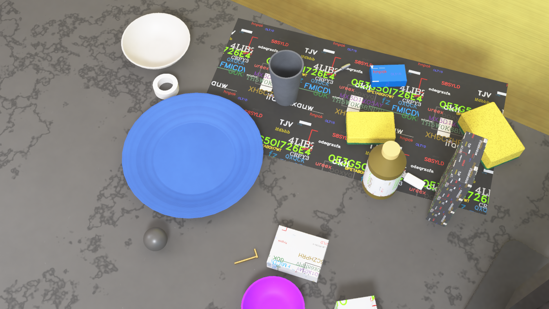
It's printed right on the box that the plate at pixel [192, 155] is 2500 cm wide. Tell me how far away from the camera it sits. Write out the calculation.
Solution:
2500 cm can't be right, so I'll go by the picture.
Actual size ≈ 26.6 cm
Opposite edges: (122, 161), (262, 149)
Apparent size = √((262 - 122)² + (161 - 149)²) = 141 px
Focal length ≈ 630 px
Distance = focal length · actual size / apparent size = 630 · 26.6 / 141 = 118.9 cm
